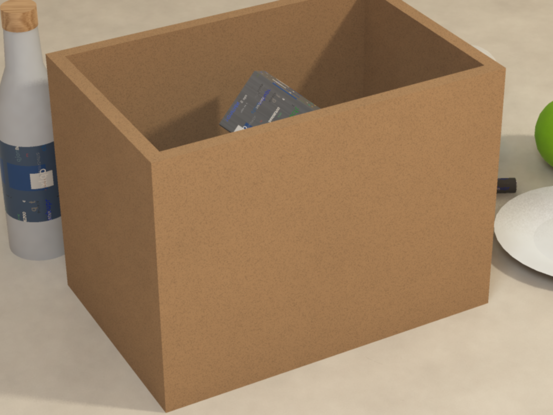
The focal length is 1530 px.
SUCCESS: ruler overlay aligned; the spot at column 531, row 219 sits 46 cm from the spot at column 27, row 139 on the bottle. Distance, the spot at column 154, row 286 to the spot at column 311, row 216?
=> 13.1 cm
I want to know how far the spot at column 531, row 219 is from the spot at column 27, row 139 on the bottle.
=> I get 46 cm.
